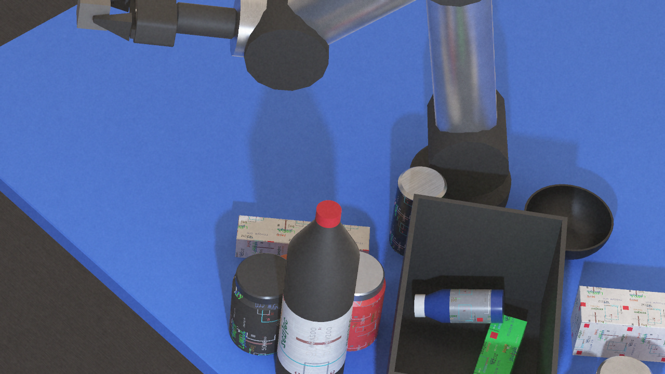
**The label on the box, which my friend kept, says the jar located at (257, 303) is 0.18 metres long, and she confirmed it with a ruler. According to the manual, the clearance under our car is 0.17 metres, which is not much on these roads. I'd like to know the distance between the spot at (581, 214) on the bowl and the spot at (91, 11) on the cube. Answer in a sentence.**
It comes to 1 metre.

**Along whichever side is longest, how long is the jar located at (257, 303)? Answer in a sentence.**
It's 0.18 metres long.

